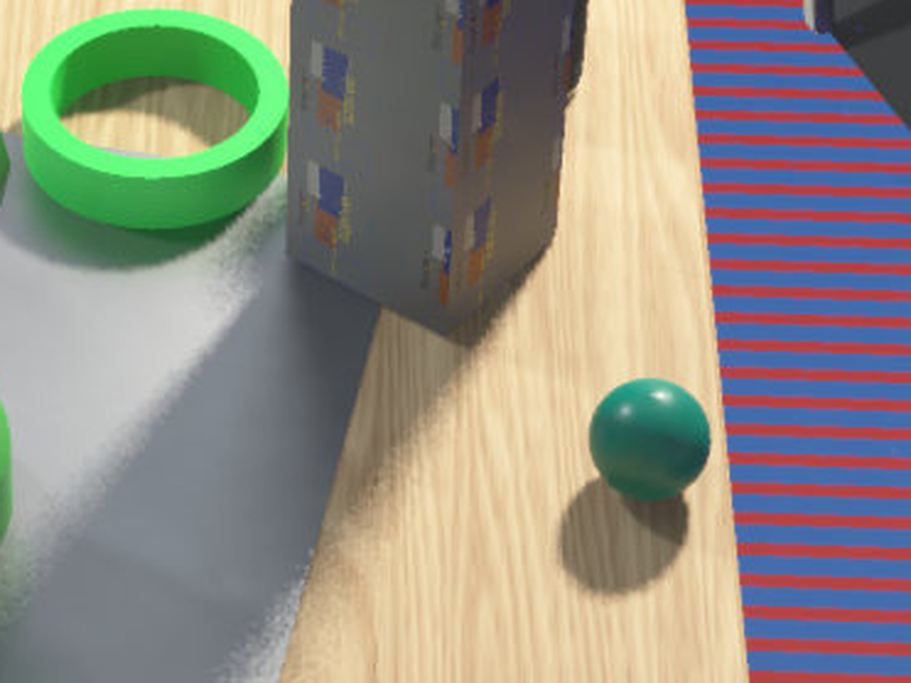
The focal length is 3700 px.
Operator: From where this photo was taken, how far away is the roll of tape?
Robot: 1.298 metres
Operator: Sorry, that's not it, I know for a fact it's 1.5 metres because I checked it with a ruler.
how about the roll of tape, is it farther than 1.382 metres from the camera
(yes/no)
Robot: yes
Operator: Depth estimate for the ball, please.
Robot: 1.365 metres
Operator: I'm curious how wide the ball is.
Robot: 0.045 metres
